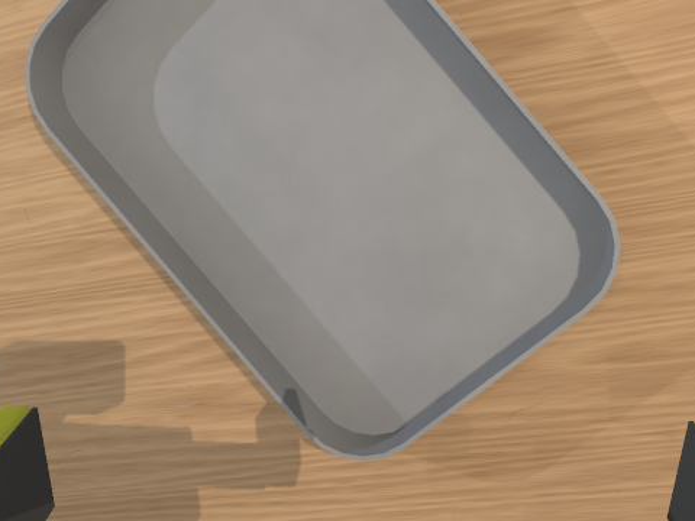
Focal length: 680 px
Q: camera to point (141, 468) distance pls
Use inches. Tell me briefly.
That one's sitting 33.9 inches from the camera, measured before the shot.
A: From what you told me, 33.9 inches.
